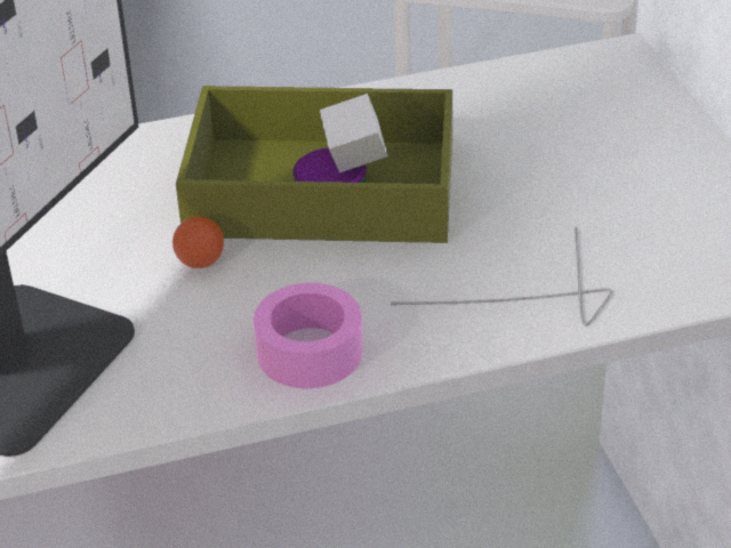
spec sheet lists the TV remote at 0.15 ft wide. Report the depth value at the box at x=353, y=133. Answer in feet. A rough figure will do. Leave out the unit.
6
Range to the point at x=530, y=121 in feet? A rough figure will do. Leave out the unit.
7
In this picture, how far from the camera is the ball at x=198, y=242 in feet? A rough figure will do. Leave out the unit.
6
